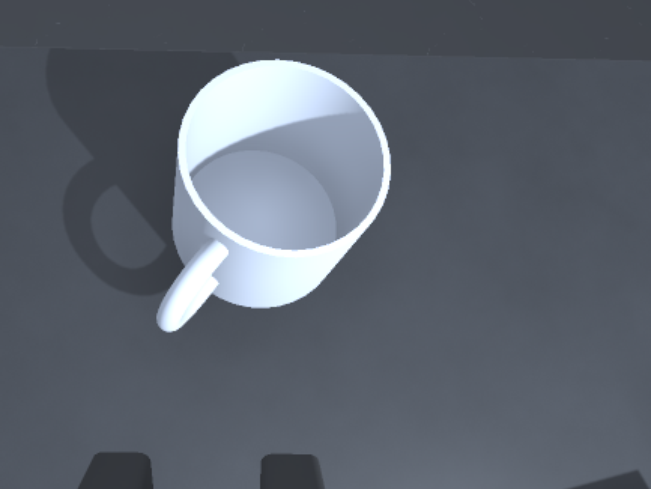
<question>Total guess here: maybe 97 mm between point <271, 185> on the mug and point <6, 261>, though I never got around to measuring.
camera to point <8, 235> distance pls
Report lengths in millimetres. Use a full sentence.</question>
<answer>Relative to the camera, point <8, 235> sits at a depth of 307 mm.</answer>
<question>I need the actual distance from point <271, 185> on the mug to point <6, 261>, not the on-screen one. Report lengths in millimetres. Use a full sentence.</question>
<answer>The distance from point <271, 185> on the mug to point <6, 261> is 136 mm.</answer>
